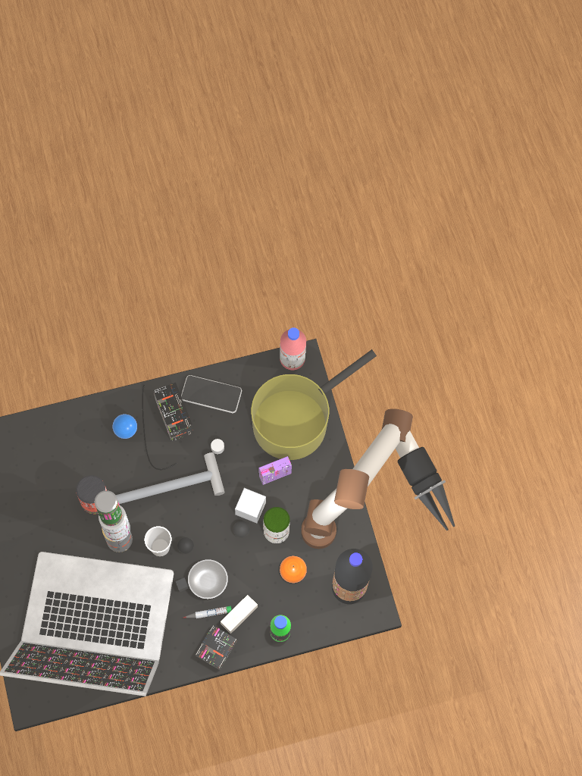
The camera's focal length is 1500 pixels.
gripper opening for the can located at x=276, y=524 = 6 cm
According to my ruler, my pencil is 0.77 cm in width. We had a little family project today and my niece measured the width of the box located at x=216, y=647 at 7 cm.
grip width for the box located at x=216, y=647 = 7 cm
